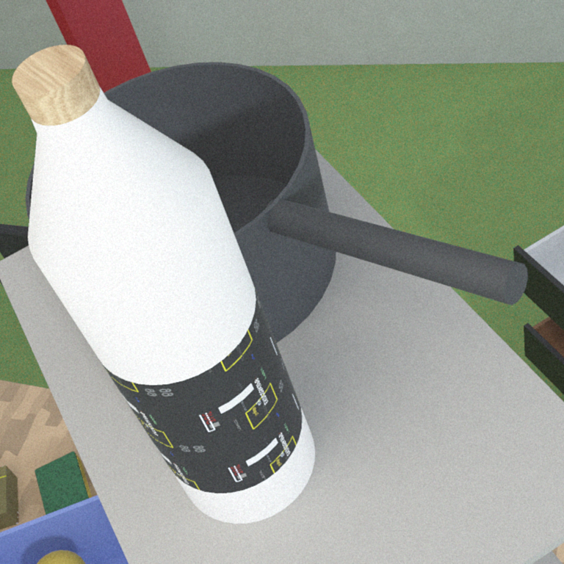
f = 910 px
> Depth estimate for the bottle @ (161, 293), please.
394 millimetres.
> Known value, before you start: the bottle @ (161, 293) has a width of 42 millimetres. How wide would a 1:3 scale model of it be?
14 millimetres.
